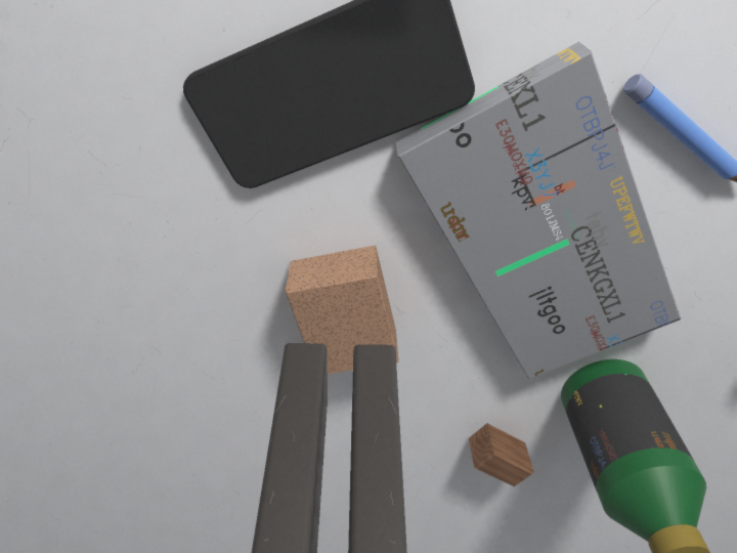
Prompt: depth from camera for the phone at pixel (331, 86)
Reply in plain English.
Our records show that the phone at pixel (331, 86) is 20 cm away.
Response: That's given as 20 cm.

